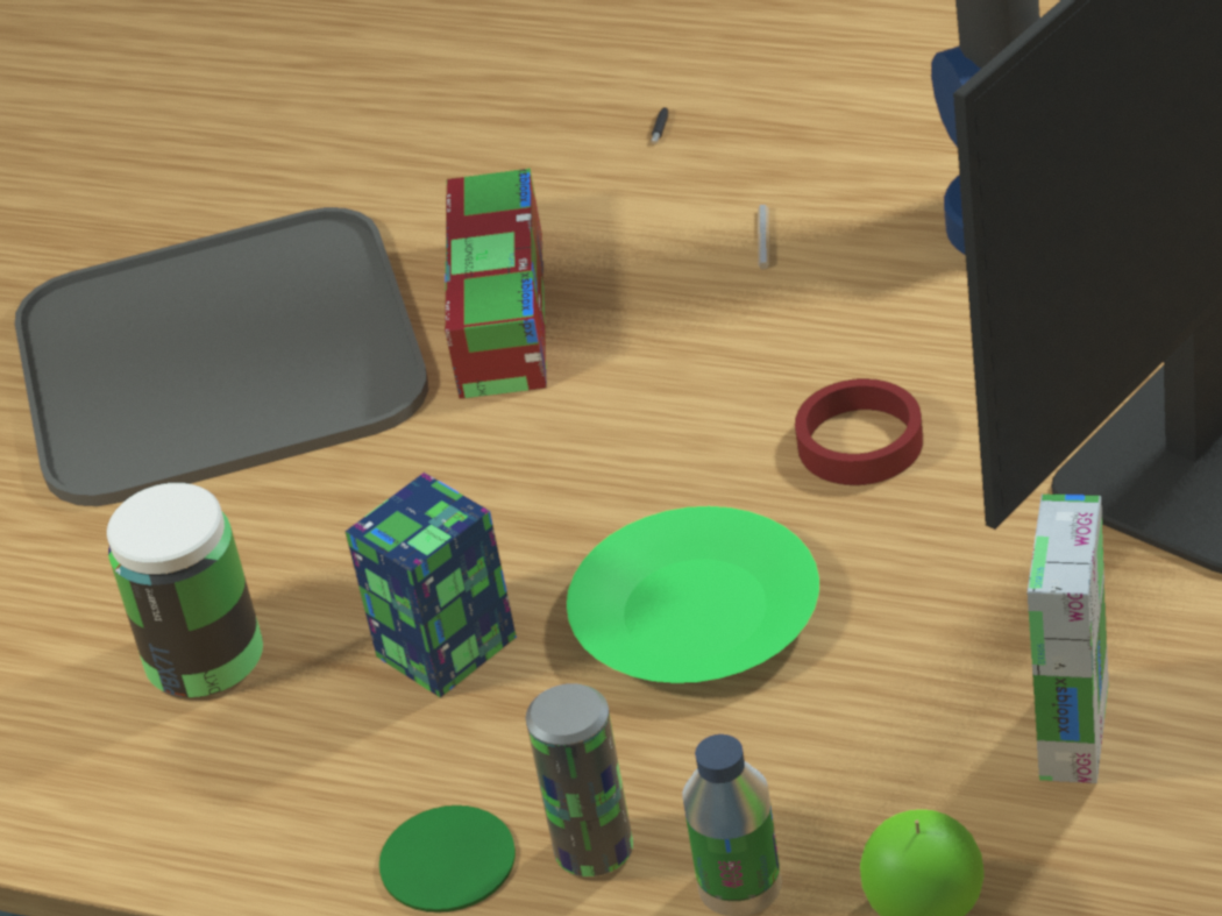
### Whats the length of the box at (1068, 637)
roughly 0.19 metres

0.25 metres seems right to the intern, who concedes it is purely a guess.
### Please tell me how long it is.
roughly 0.19 metres

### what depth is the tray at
roughly 2.56 metres

